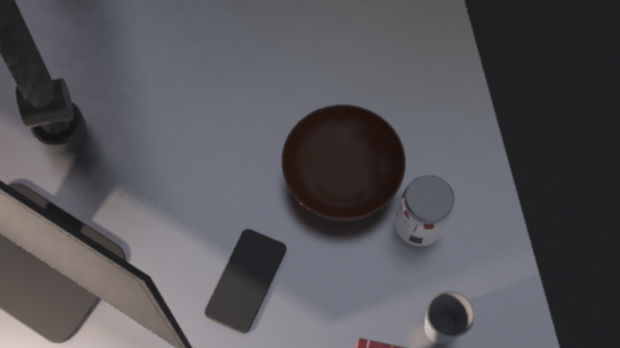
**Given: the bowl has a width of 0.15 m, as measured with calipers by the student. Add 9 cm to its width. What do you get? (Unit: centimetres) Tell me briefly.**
It works out to 24 cm.

